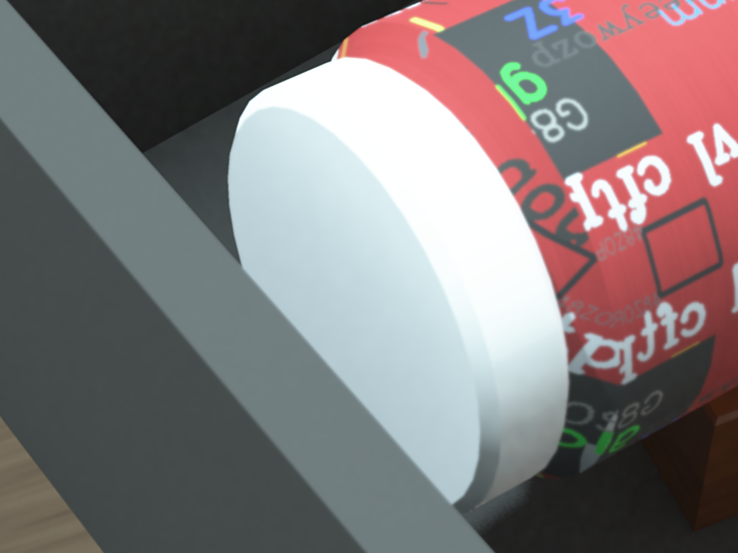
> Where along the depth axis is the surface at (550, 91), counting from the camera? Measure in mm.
289 millimetres
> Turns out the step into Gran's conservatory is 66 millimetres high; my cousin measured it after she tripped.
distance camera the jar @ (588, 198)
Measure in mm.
285 millimetres
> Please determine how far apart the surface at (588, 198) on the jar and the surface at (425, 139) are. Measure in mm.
23 millimetres
